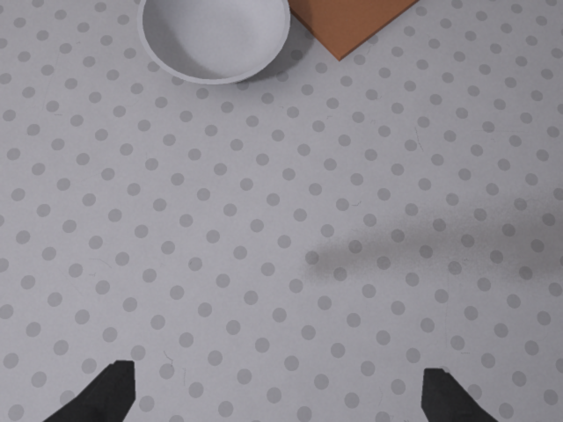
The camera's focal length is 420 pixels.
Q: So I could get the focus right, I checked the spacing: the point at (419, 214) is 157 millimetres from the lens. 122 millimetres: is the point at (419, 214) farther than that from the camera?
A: yes
